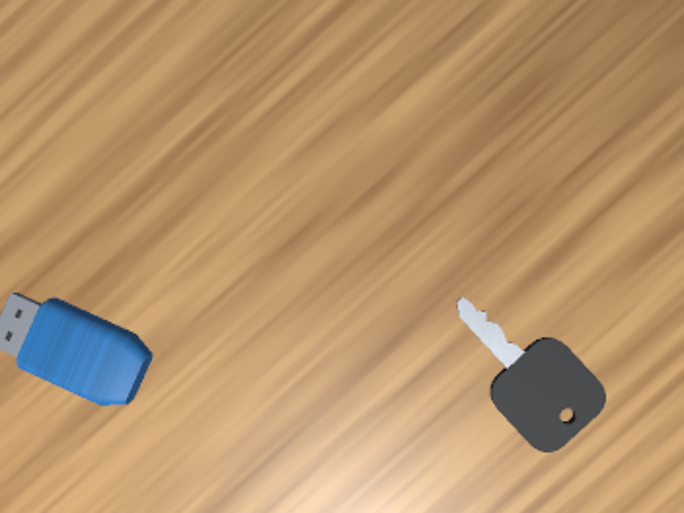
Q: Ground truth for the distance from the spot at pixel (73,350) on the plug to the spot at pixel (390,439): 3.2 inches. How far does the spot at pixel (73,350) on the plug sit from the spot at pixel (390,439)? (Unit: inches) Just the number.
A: 3.2
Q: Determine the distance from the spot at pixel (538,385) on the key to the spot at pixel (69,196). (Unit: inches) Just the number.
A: 5.1
